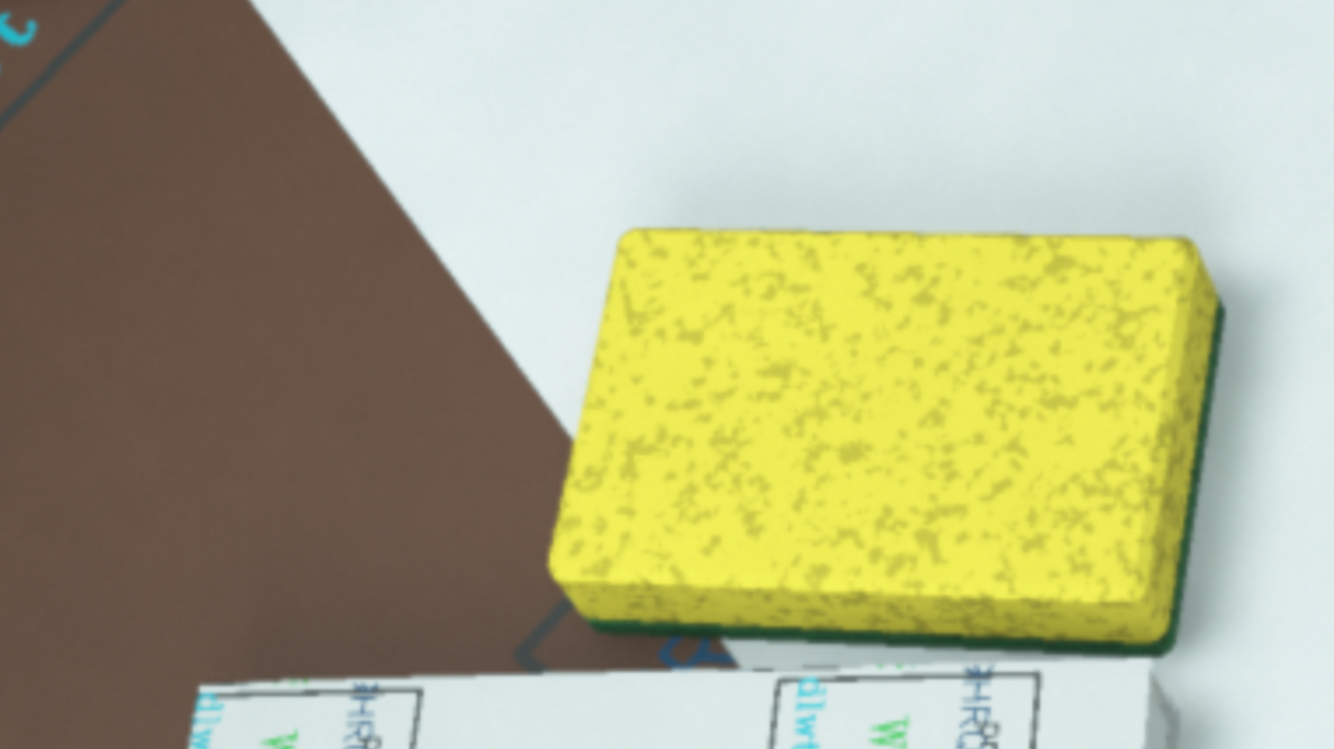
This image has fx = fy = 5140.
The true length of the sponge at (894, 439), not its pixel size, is 117 mm.
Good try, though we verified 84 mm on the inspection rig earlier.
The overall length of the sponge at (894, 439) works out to 84 mm.
